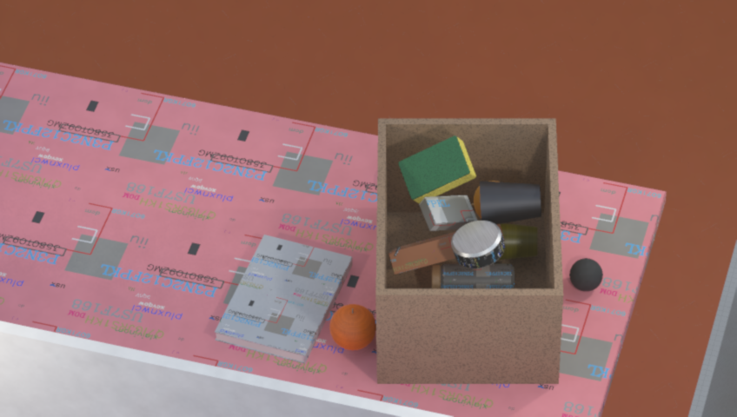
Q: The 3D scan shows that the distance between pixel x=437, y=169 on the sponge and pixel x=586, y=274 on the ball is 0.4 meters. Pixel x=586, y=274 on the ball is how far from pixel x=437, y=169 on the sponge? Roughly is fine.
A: It comes to 0.4 meters.
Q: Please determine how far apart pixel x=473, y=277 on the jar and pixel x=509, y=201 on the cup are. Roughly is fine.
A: It comes to 0.2 meters.
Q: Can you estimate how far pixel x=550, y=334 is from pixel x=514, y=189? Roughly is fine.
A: Straight line: 0.3 meters.
